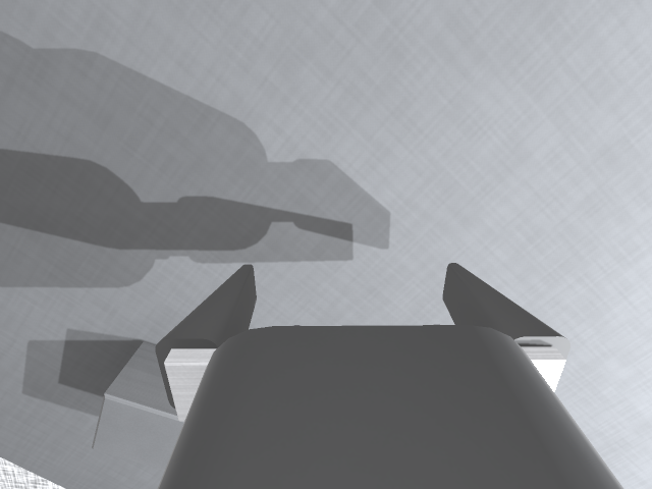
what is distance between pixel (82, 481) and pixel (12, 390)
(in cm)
8.5 centimetres
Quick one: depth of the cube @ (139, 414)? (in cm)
16.9 centimetres
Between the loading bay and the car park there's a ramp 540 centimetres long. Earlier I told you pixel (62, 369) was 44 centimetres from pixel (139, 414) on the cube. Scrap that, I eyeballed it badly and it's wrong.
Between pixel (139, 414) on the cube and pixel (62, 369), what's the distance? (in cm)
7.9 centimetres
